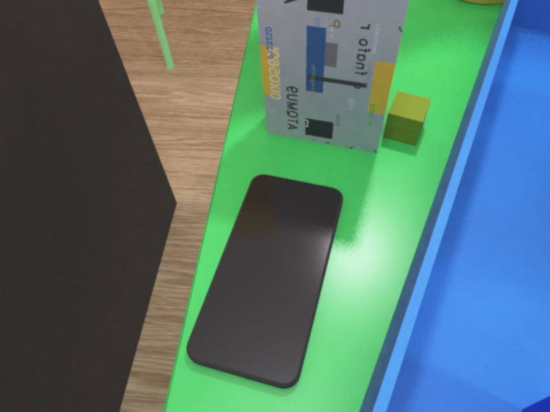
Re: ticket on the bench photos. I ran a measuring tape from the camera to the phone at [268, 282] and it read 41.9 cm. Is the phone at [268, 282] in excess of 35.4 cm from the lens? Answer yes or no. yes
